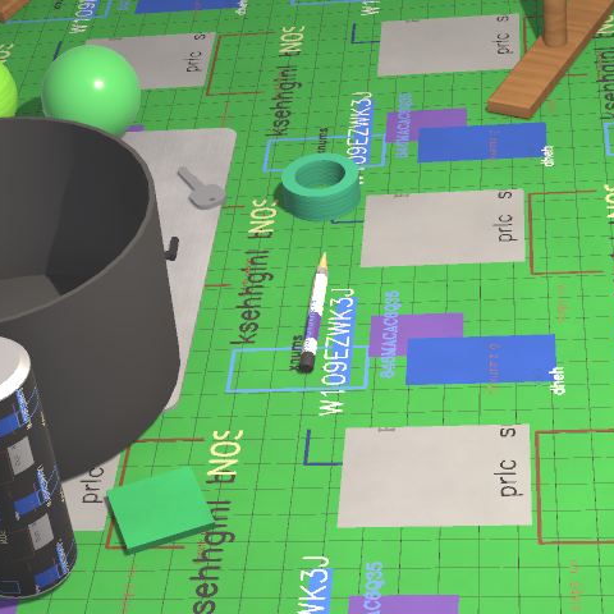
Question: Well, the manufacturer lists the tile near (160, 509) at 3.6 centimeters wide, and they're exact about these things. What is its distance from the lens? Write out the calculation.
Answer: True span ≈ 3.6 cm (your figure)
Edges: (117, 523), (202, 496)
Span in pixels = sqrt((202 - 117)^2 + (523 - 496)^2) = 89 px
Focal length ≈ 1860 px
Depth = focal length * true span / span in pixels = 1860 * 3.6 / 89 = 75.2 cm
